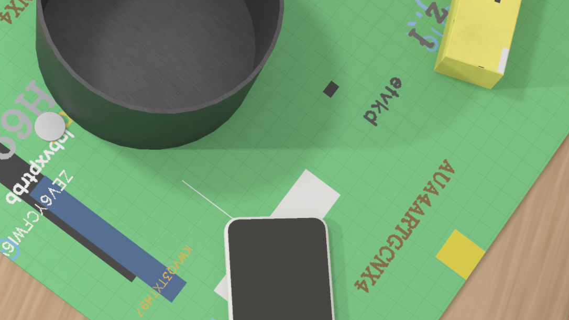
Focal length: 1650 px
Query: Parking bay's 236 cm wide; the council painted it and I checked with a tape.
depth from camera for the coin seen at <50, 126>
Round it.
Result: About 118 cm.
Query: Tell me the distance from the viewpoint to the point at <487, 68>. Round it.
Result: Maybe 122 cm.
